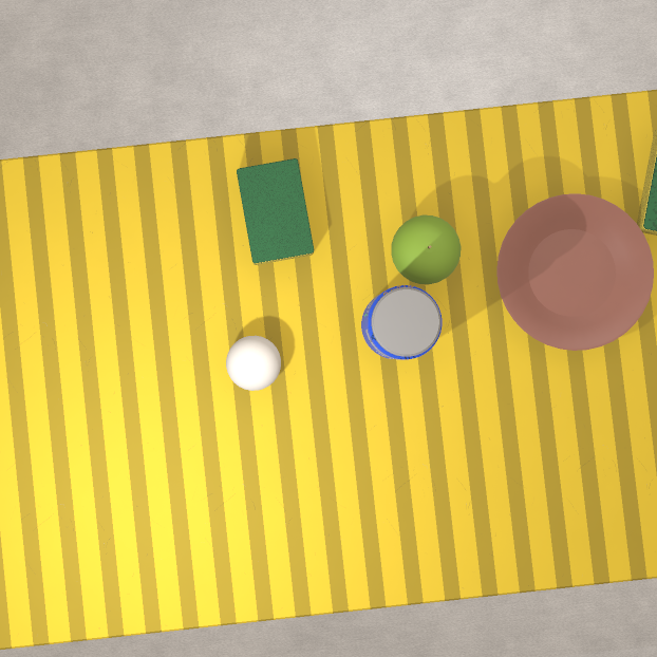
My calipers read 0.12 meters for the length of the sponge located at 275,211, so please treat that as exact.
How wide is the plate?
0.2 meters
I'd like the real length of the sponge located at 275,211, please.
0.12 meters
